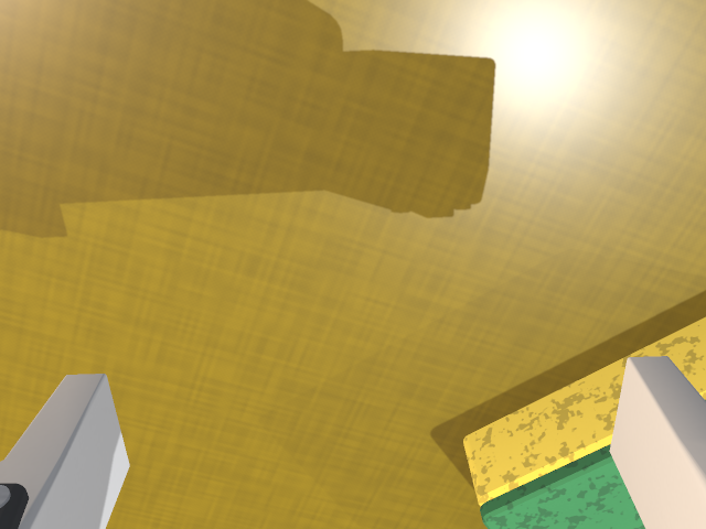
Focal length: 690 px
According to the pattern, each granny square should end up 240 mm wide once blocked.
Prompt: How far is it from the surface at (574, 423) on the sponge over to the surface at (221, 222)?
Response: About 123 mm.

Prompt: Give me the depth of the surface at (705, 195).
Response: About 195 mm.

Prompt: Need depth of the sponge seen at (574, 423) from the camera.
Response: About 211 mm.

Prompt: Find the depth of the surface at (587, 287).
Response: About 209 mm.

